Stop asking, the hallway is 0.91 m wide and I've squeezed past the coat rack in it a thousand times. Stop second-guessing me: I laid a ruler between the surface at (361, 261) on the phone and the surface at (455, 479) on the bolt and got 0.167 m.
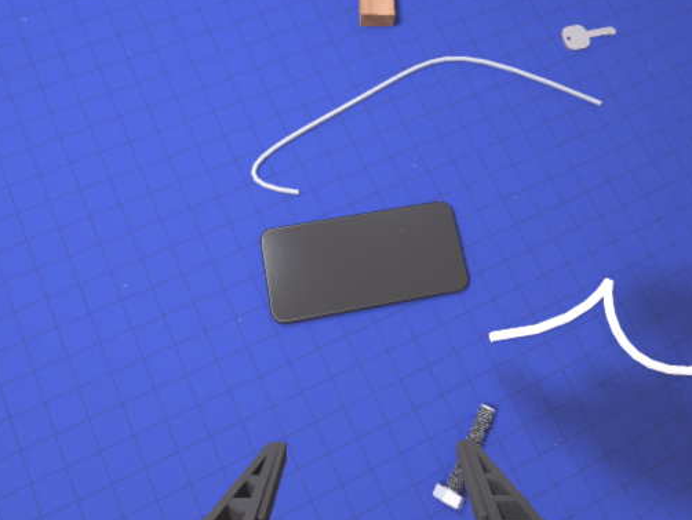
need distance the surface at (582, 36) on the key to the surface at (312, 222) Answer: I get 0.298 m.
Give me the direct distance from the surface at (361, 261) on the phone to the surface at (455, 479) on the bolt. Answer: No need to estimate: it's 0.167 m.
